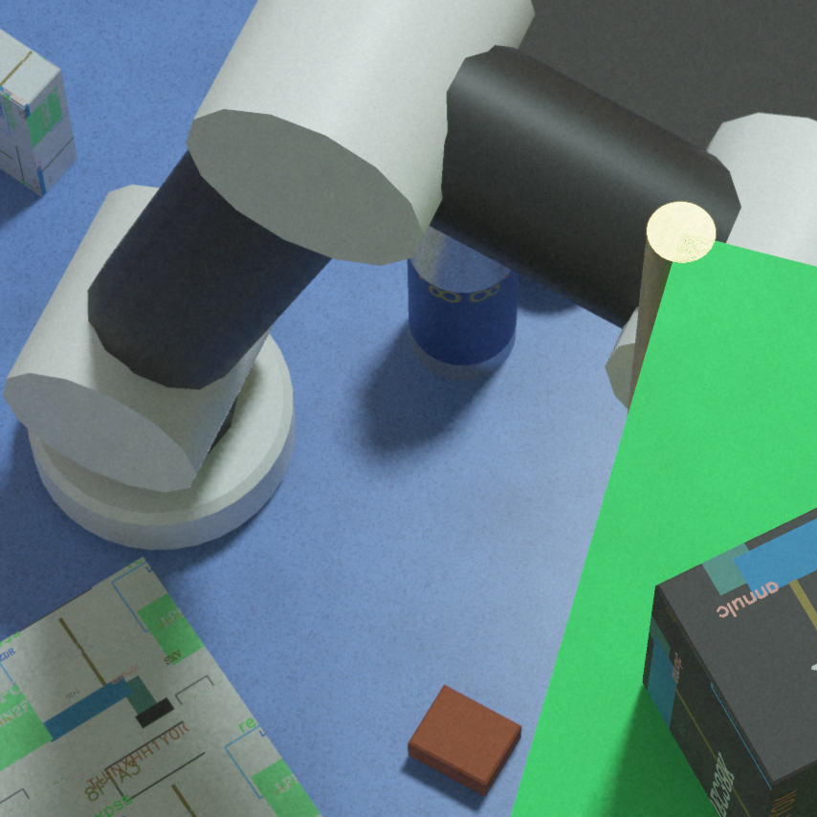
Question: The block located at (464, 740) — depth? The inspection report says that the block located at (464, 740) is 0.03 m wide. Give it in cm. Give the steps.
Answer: Real size = 3.0 cm (from the question)
Endpoints: (423, 718), (506, 762)
Size in pixels = sqrt((506 - 423)**2 + (762 - 718)**2) = 94 px
Focal length ~ 3610 px
Depth = focal length * real size / size in pixels = 3610 * 3.0 / 94 = 115.2 cm
